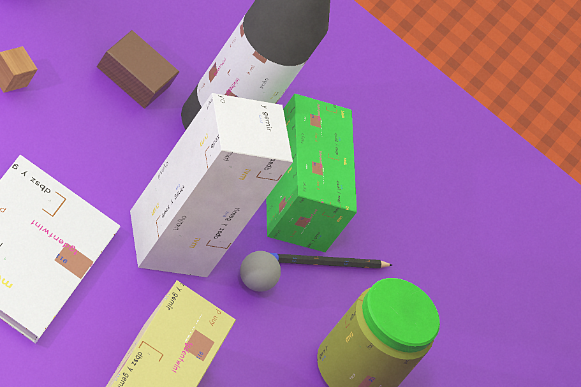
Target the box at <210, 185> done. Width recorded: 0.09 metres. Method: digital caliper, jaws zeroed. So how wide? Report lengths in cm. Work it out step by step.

Actual span ≈ 9.0 cm (given)
So the width is 9.0 cm.
